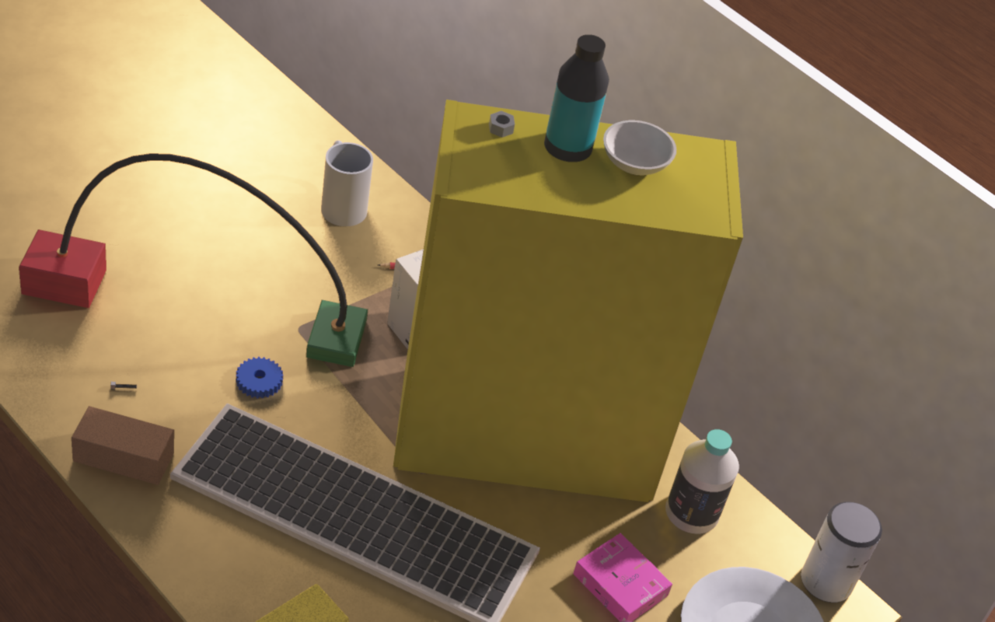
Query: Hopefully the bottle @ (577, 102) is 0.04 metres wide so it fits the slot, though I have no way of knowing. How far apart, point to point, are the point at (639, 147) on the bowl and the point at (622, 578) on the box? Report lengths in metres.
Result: 0.51
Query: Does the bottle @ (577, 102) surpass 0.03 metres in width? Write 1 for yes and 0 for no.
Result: 1
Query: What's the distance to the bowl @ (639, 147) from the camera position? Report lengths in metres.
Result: 1.83
